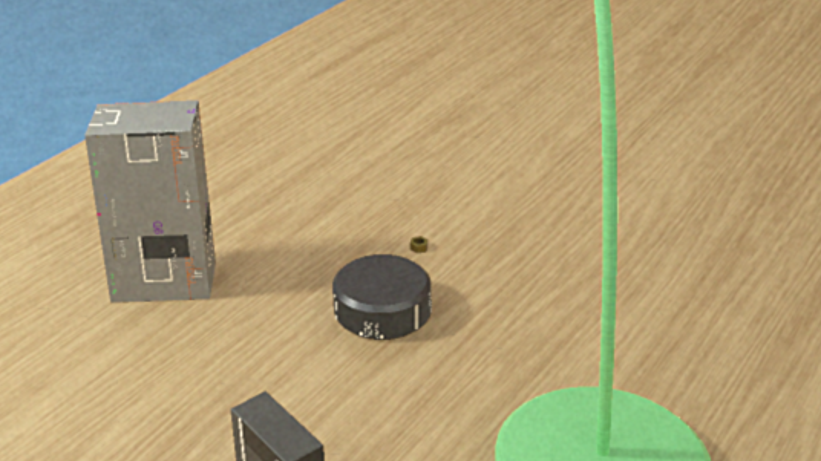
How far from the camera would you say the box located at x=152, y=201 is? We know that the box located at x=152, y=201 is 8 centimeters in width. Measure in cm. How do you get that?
Physical size = 8.0 cm (as stated)
Endpoints: (95, 208), (206, 196)
Size in pixels = sqrt((206 - 95)^2 + (208 - 196)^2) = 112 px
Focal length: about 1150 px
Distance = focal length * physical size / size in pixels = 1150 * 8.0 / 112 = 82.1 cm
